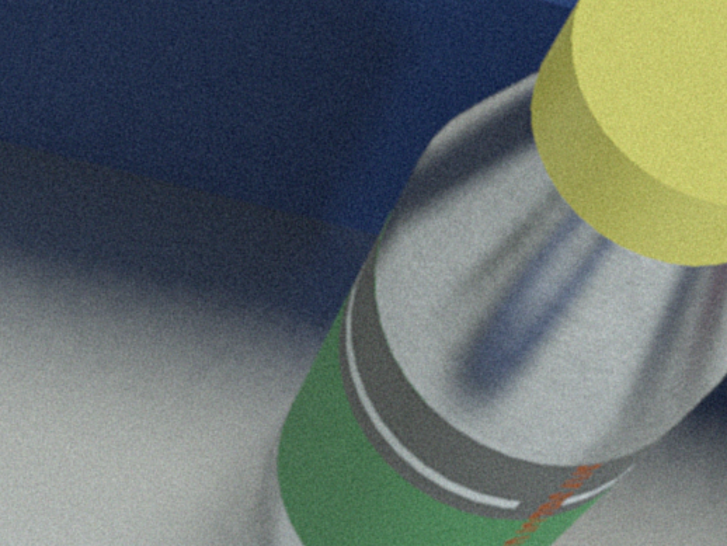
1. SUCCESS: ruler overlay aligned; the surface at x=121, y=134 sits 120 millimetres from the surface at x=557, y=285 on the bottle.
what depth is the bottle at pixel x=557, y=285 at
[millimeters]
186 millimetres.
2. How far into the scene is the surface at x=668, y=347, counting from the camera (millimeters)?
191 millimetres.
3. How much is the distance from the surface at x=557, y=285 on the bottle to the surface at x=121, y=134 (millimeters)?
120 millimetres.
